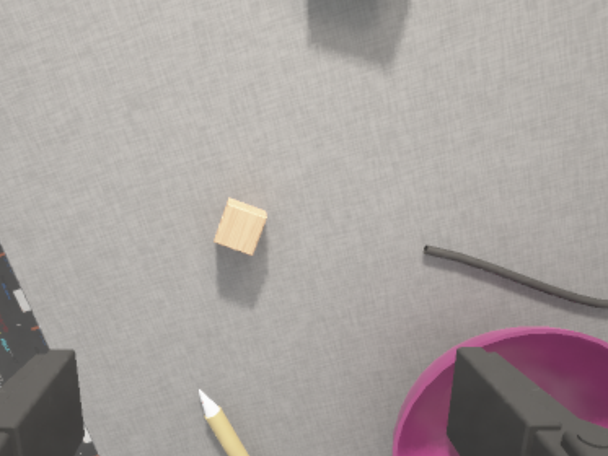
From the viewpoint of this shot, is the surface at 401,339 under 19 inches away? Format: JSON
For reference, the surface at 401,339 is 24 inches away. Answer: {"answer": false}
